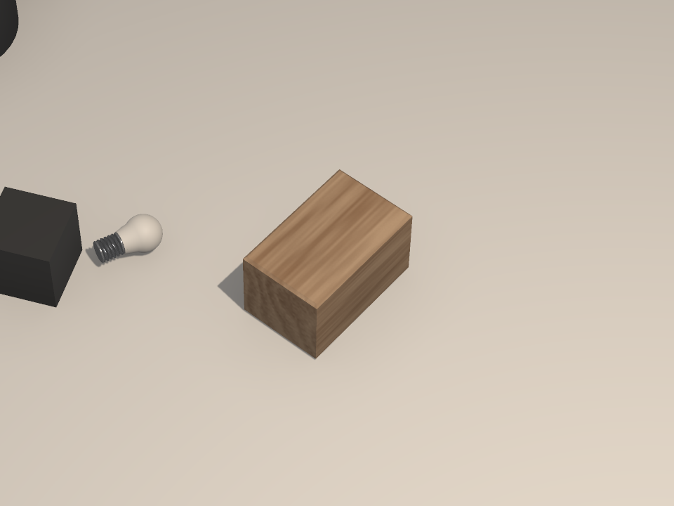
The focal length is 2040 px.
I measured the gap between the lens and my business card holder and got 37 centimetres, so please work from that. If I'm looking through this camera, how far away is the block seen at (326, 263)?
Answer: 95.1 centimetres
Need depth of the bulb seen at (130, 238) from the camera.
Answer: 99.3 centimetres
